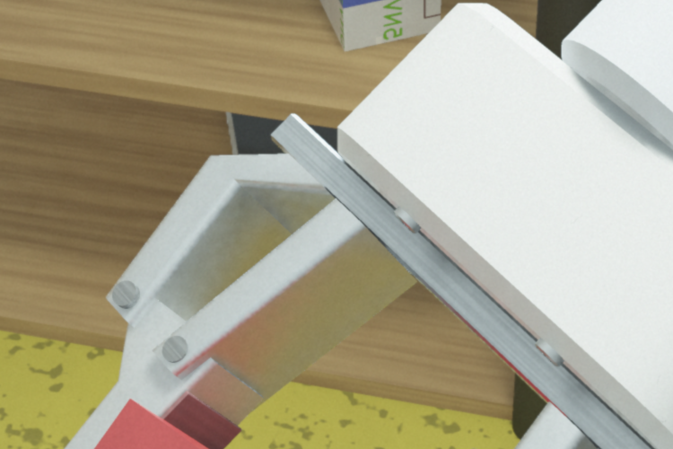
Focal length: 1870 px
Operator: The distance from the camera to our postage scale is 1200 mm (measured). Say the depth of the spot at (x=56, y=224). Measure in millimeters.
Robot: 807
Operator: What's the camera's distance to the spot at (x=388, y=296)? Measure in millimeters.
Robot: 320
